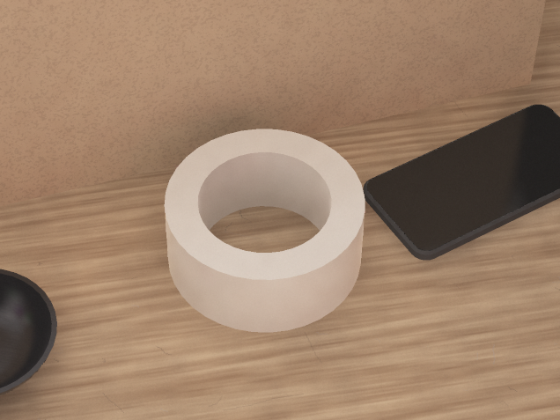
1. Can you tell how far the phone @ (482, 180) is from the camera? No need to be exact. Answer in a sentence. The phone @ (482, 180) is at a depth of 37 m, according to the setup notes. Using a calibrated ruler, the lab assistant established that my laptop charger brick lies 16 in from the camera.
I think there's been a mix-up: it looks like 37 in, not 37 m.
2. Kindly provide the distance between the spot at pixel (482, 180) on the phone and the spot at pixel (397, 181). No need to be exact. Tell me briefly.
The distance is about 2 in.
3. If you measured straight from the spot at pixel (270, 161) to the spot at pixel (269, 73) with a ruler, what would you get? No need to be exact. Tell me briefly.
~2 in
